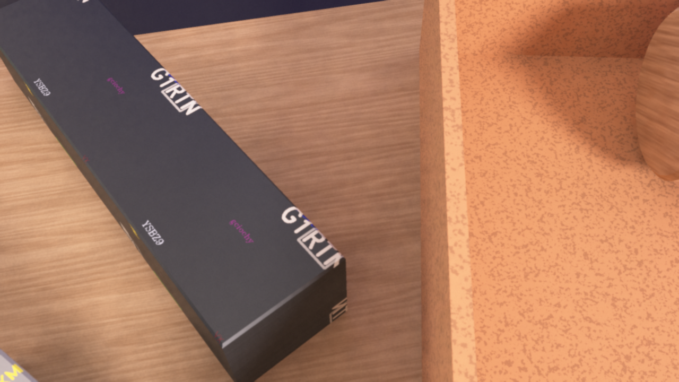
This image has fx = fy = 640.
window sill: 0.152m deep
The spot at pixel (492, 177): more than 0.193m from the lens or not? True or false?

true

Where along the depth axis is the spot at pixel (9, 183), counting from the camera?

approximately 0.257m

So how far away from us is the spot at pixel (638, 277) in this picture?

approximately 0.223m

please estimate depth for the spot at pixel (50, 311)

approximately 0.223m

